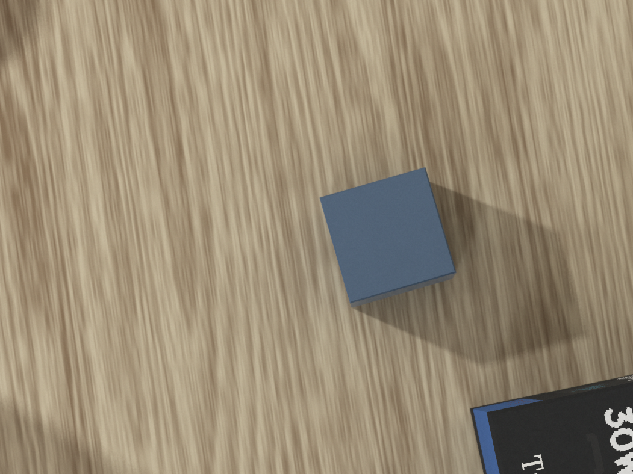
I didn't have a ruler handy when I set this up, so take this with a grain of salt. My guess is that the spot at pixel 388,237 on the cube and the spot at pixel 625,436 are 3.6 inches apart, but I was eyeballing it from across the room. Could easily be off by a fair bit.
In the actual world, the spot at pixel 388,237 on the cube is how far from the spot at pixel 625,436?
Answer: 3.3 inches.
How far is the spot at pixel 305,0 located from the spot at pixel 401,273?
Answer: 3.1 inches.
